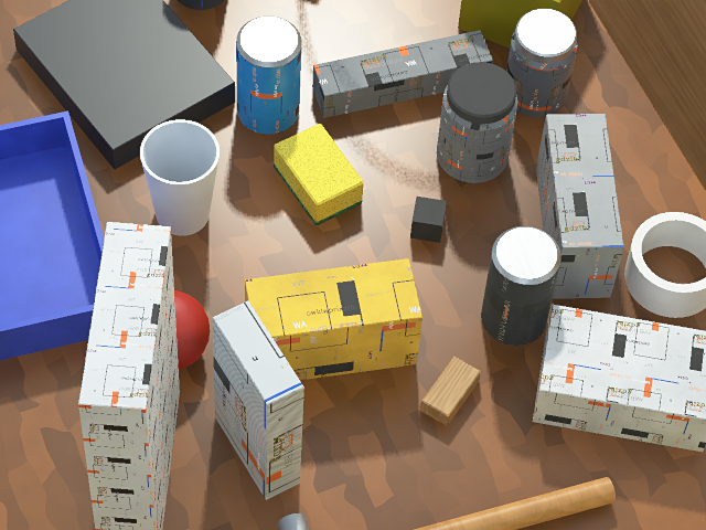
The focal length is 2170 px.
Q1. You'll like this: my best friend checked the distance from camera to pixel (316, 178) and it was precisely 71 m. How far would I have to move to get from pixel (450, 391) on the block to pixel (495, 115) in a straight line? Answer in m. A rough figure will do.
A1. 0.3 m.

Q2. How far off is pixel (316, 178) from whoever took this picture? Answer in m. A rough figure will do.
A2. I think there's been a mix-up: it looks like 2.2 m, not 71 m.

